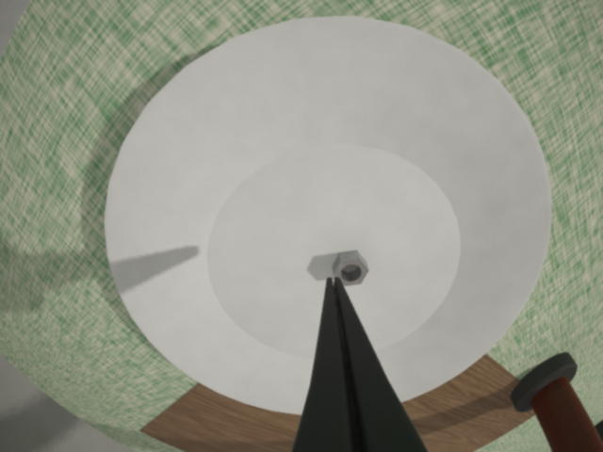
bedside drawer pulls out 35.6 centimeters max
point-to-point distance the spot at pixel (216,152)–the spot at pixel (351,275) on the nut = 9.2 centimeters.
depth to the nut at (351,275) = 15.4 centimeters.
